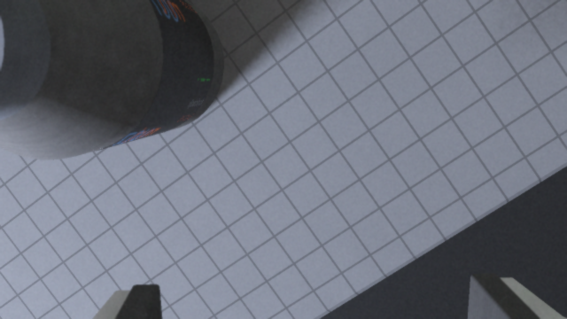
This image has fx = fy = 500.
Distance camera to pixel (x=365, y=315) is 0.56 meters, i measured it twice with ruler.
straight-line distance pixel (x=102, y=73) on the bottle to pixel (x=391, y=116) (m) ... 0.092
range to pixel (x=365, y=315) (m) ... 0.56
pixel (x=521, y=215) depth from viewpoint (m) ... 0.536
